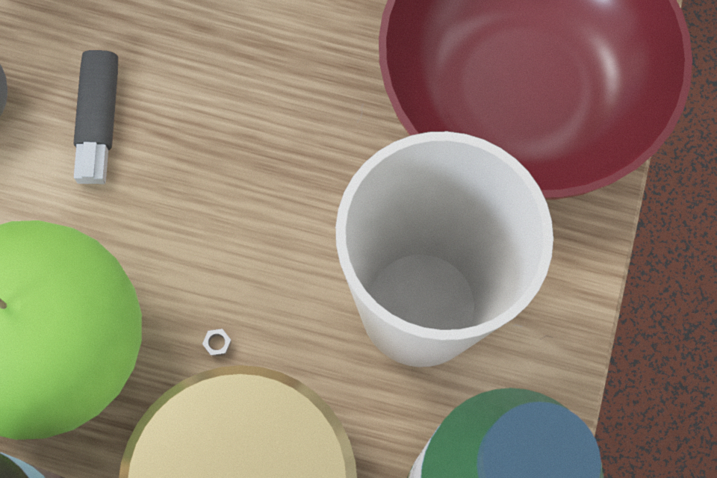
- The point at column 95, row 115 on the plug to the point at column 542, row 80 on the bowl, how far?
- 18.7 centimetres
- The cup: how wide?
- 6.9 centimetres
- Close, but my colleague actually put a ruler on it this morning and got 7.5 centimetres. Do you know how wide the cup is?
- 7.5 centimetres
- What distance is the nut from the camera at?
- 48.7 centimetres
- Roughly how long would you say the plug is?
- 6.2 centimetres
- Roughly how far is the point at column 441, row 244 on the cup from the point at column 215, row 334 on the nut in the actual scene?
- 10.4 centimetres
